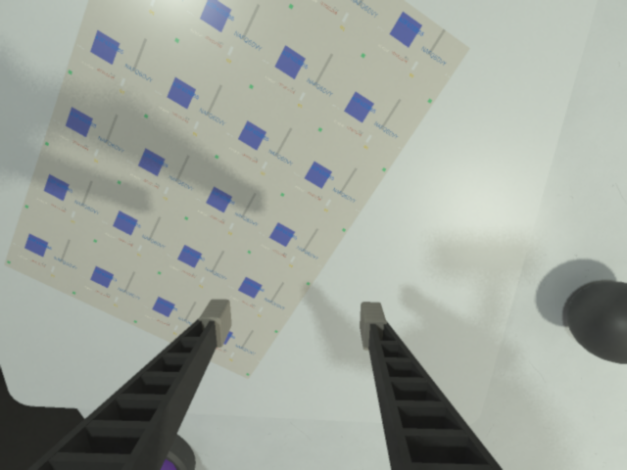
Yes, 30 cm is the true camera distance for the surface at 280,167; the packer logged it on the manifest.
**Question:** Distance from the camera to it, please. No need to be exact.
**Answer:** The answer is 30 cm.

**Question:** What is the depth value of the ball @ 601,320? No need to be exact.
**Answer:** That's 29 cm.

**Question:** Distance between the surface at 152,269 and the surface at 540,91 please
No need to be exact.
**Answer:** 37 cm

